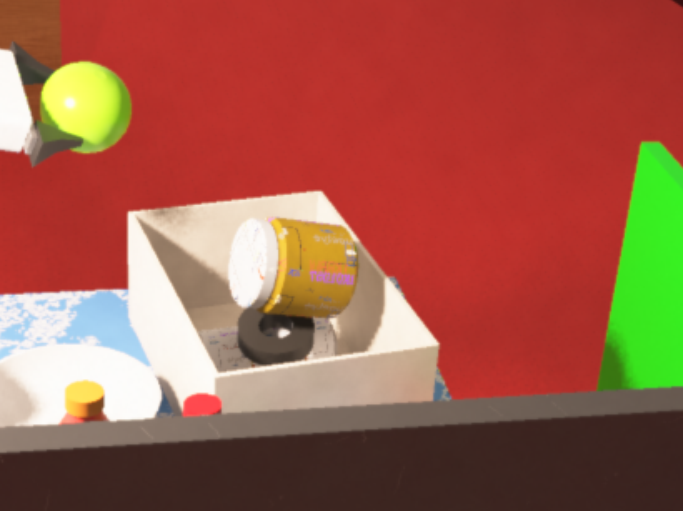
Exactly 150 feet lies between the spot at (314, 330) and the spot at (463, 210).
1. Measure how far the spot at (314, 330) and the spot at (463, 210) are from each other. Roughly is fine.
It looks closer to 8 feet, so I'd double-check that 150 feet.
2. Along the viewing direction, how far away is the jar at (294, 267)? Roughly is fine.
~4 feet
